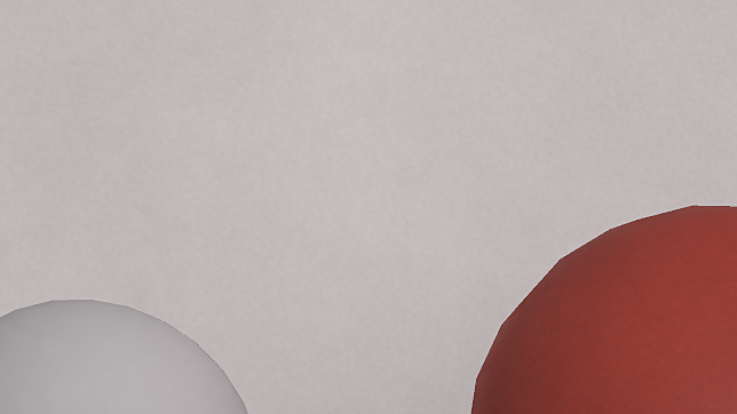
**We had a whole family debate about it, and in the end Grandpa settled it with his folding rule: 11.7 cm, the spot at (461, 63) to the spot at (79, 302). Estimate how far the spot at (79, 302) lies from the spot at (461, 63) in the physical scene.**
11.7 cm

